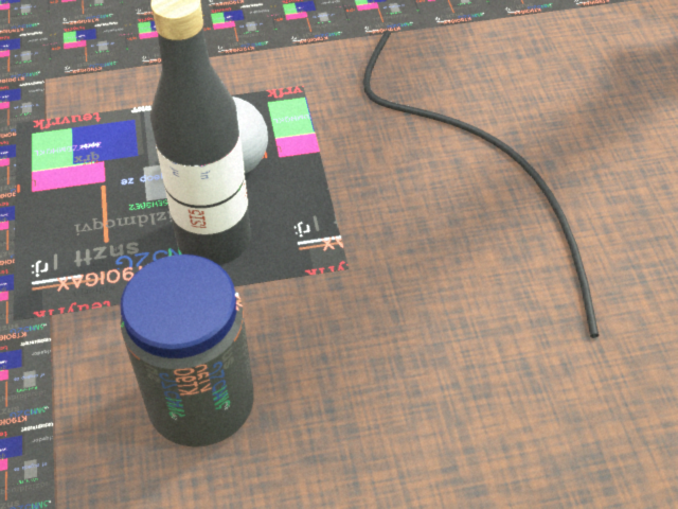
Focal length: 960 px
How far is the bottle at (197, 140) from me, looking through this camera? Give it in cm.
65.1
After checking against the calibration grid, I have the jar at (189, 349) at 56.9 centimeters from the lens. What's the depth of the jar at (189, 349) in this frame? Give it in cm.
56.9
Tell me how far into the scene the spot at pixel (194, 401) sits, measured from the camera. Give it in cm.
61.1
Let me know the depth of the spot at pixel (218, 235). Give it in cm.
73.4
